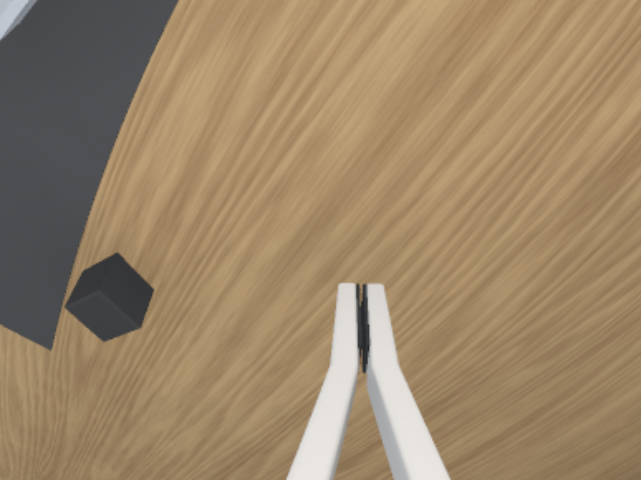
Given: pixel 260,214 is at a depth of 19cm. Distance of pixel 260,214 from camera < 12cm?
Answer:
Nope
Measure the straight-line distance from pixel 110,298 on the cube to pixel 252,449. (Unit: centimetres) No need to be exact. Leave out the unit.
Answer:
20
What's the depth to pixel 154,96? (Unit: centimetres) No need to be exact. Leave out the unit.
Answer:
16
